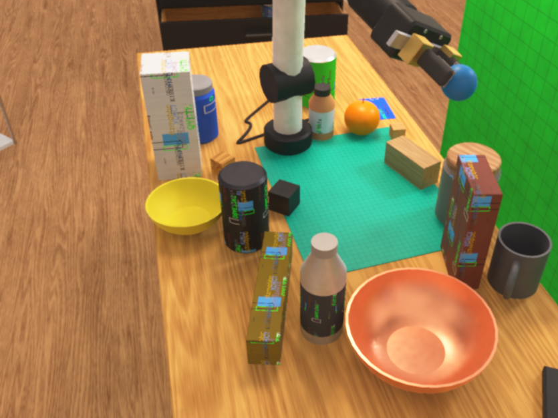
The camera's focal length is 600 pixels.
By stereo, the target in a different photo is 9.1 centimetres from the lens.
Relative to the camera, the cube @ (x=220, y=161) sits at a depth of 99 centimetres.
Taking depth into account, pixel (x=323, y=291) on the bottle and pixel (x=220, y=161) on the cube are 39 centimetres apart.
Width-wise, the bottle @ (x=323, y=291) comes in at 5 centimetres.
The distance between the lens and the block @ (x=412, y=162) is 99 centimetres.
